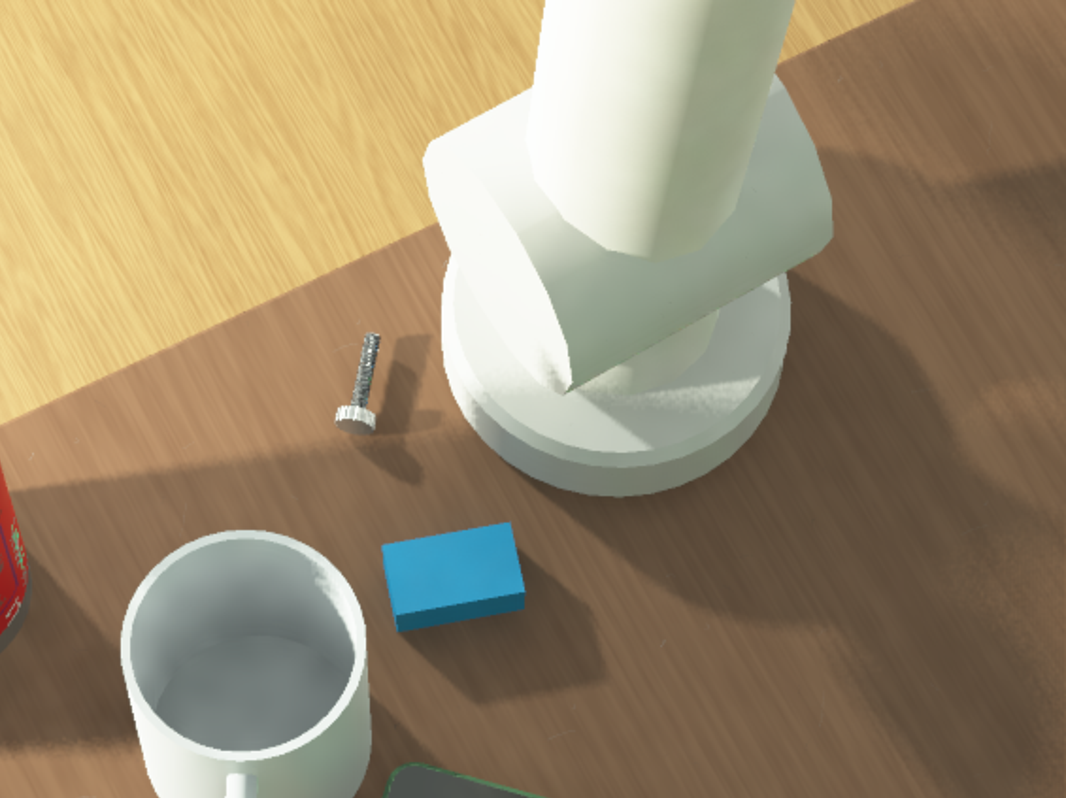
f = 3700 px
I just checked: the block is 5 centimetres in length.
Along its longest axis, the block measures 5 centimetres.
